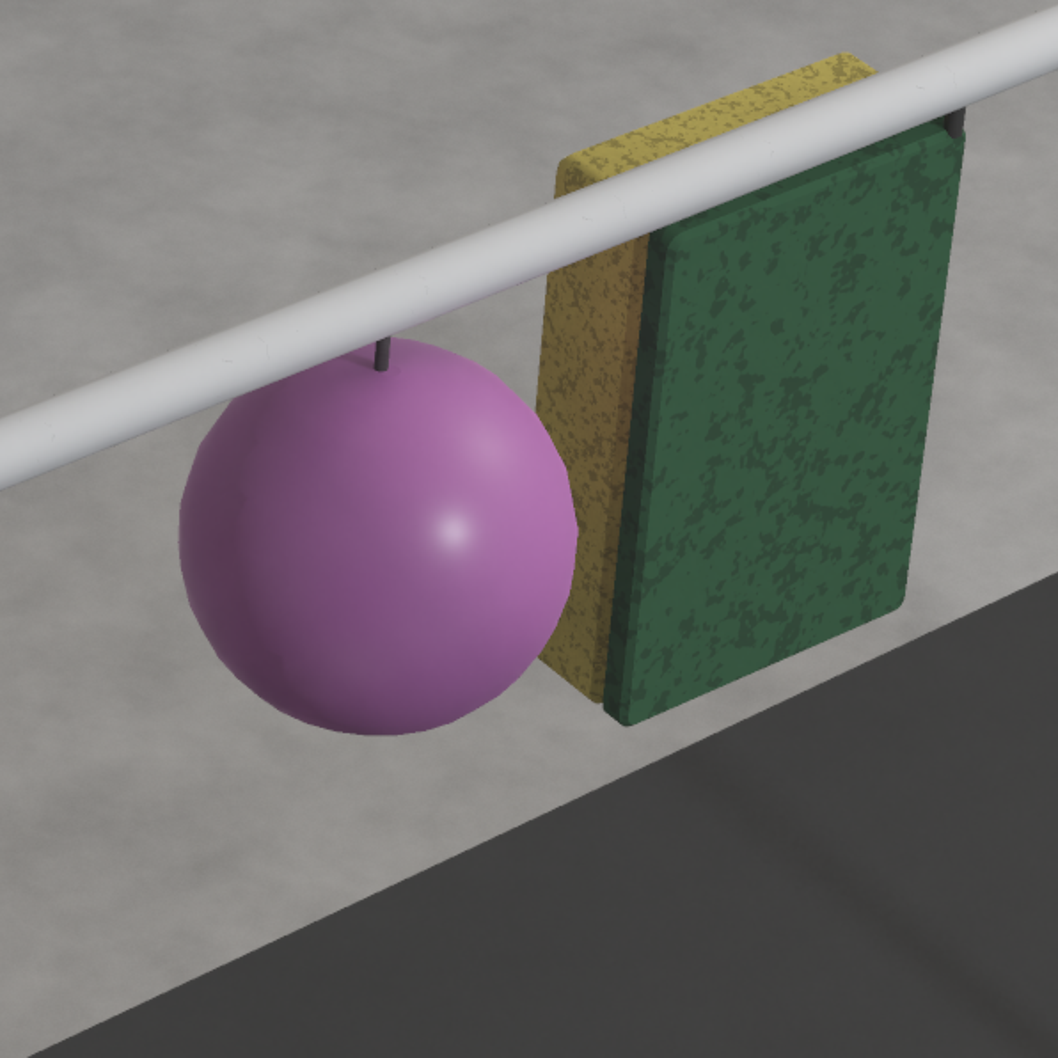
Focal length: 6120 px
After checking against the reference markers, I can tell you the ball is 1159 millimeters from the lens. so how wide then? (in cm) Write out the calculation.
Distance ≈ 115.9 cm, as given
Opposite edges: (197, 618), (564, 471)
Apparent span = √((564 − 197)² + (618 − 471)²) = 395 px
Actual span = distance × apparent span ÷ focal length = 115.9 × 395 ÷ 6120 = 7.5 cm
